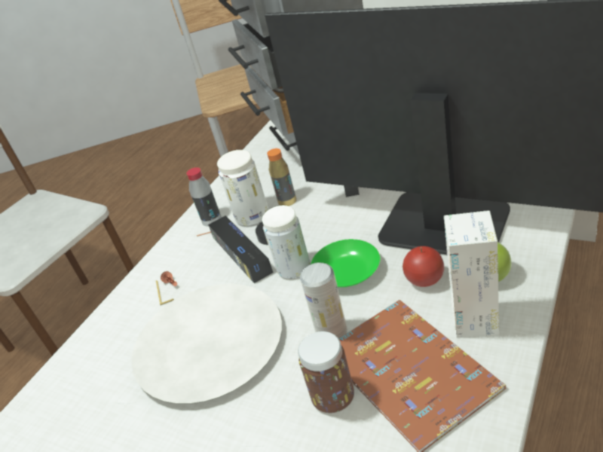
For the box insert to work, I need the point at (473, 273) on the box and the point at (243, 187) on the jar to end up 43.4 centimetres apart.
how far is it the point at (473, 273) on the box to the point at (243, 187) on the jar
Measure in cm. 53.6 cm.
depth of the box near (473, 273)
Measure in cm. 85.6 cm.
